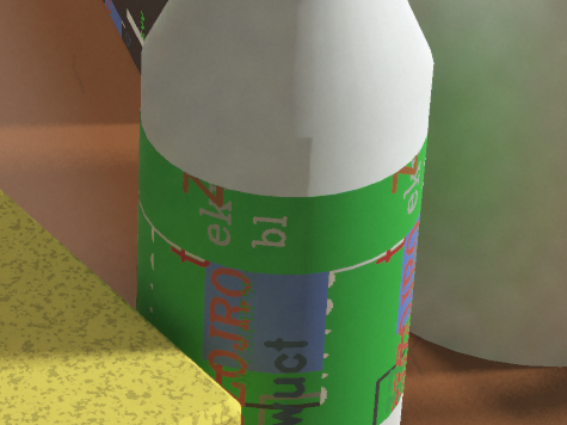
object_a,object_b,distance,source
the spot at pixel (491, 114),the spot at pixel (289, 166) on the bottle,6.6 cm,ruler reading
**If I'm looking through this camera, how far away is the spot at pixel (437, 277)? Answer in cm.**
51.3

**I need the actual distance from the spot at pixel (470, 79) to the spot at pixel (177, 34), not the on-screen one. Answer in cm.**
7

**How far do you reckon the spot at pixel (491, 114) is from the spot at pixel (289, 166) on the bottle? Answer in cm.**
6.6

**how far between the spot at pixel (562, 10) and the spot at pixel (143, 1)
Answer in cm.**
13.5

